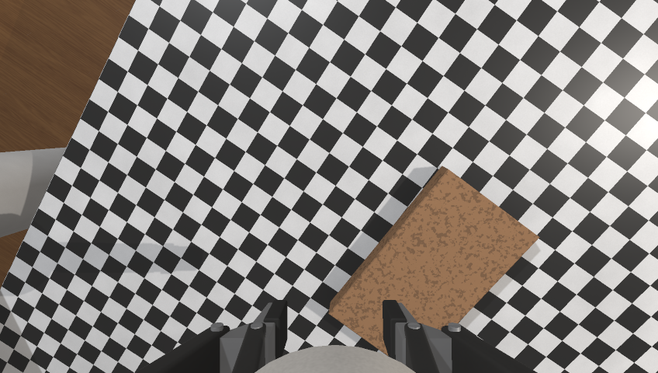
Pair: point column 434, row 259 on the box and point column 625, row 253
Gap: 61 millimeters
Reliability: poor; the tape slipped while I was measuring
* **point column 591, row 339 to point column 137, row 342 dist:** 409 millimeters
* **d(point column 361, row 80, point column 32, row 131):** 1356 millimeters
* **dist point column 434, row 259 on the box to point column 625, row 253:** 153 millimeters
